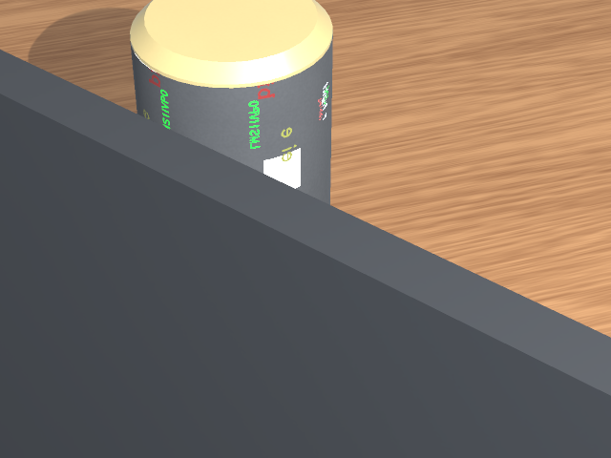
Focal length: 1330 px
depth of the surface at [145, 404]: 277 mm
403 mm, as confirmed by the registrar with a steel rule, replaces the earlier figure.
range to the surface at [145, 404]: 403 mm
